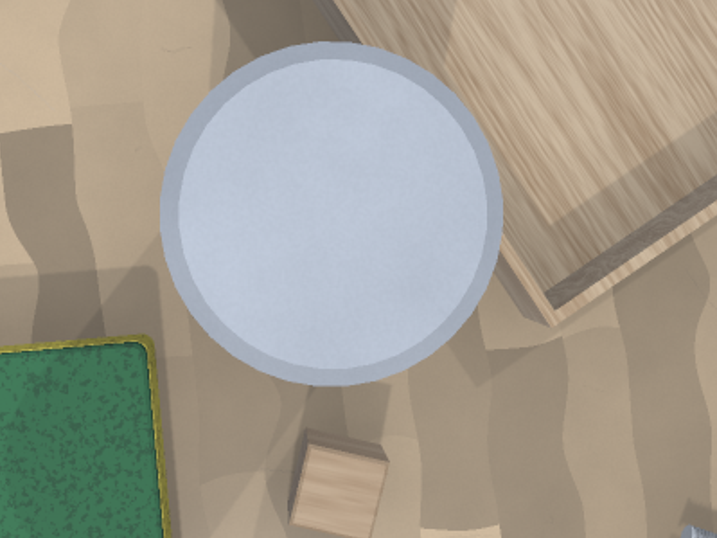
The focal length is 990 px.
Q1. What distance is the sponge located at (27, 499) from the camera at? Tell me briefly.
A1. Roughly 277 millimeters from the viewpoint.

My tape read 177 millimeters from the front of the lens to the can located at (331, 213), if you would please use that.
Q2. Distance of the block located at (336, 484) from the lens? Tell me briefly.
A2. 275 millimeters from the camera.

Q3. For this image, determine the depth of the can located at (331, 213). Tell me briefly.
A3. The depth is 177 millimeters.

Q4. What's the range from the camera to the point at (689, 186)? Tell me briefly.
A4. 301 millimeters.

